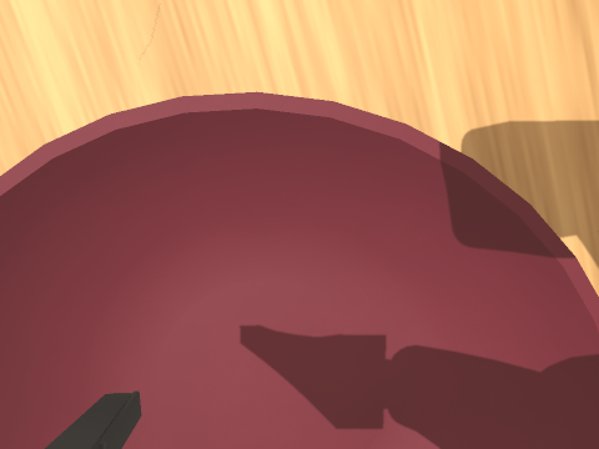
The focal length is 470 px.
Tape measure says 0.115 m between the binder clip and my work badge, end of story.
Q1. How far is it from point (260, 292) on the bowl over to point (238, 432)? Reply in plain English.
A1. Close to 0.044 m.

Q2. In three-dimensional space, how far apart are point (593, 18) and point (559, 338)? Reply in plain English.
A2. Just about 0.081 m.

